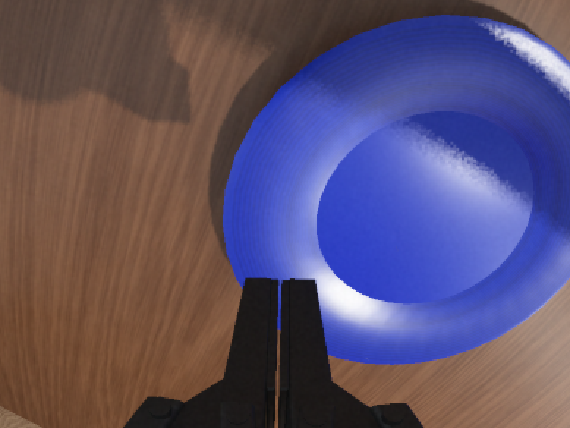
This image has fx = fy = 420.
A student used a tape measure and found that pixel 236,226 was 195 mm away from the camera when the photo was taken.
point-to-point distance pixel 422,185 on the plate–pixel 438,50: 67 mm
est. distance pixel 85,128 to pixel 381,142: 143 mm
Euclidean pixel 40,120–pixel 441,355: 270 mm
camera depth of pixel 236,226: 195 mm
